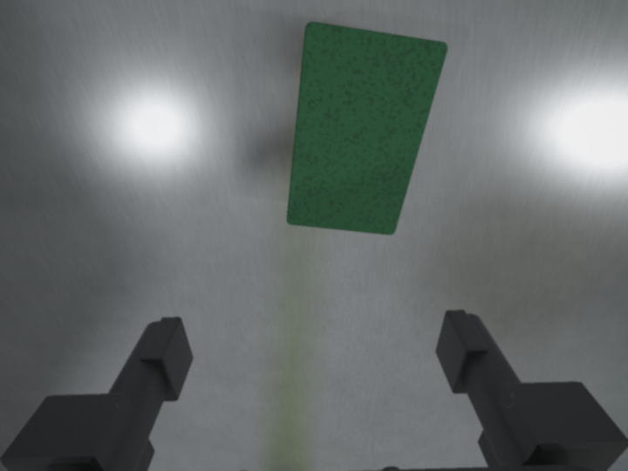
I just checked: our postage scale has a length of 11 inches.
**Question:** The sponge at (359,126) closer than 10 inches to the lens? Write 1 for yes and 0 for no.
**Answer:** 1

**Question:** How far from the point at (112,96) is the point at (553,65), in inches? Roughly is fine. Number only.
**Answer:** 10

